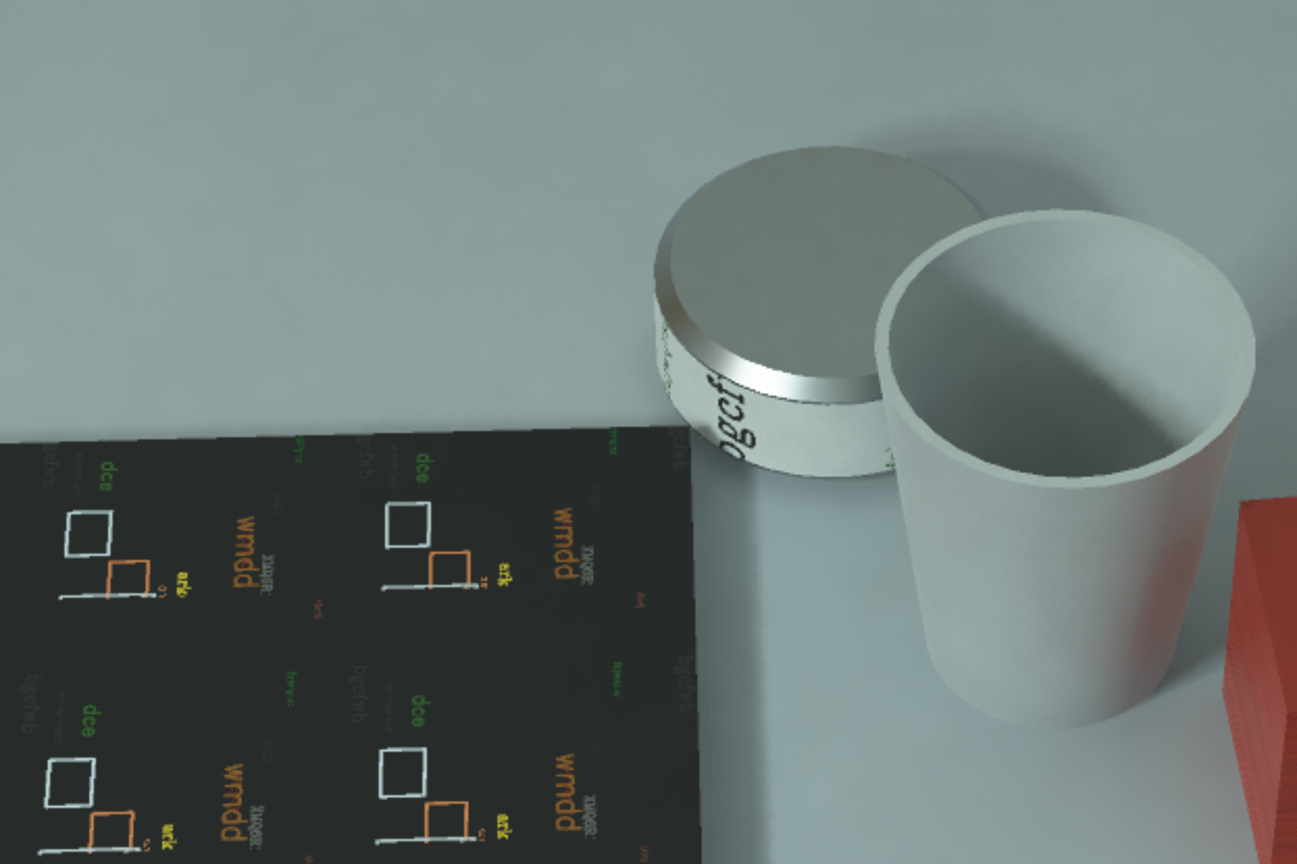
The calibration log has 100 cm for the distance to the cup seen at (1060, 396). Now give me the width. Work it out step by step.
Depth = 100.0 cm (from the question)
Endpoints: (902, 495), (1236, 436)
Size in the image = sqrt((1236 - 902)**2 + (495 - 436)**2) = 339 px
Focal length ~ 5100 px
Real size = depth * size in the image / focal length = 100.0 * 339 / 5100 = 6.6 cm
